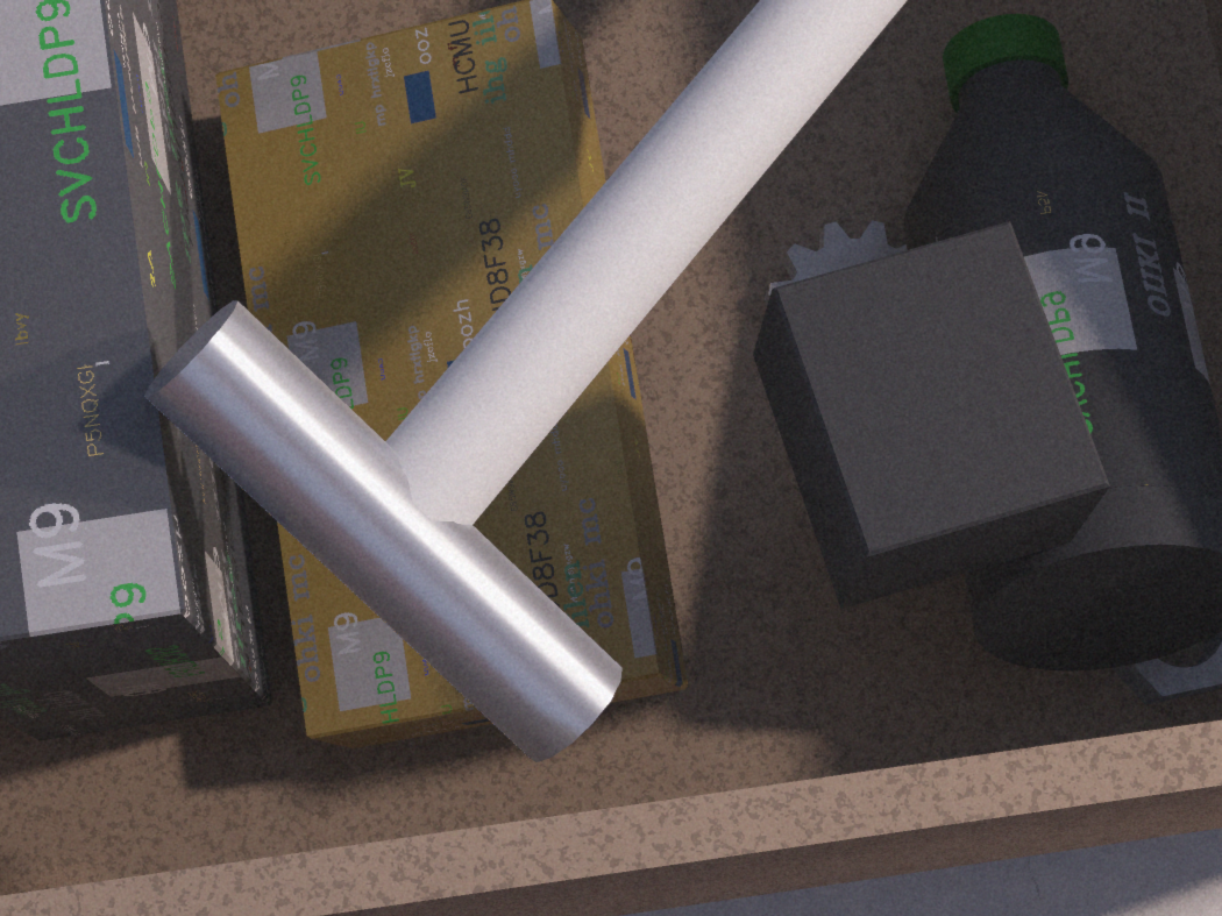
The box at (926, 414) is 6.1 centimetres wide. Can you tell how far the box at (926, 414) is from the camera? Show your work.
Actual size = 6.1 cm, as given
Edges: (789, 460), (1064, 365)
Size in the image = √((1064 − 789)² + (460 − 365)²) = 291 px
Focal length ≈ 3140 px
Depth = focal length × actual size / size in the image = 3140 × 6.1 / 291 = 65.8 cm
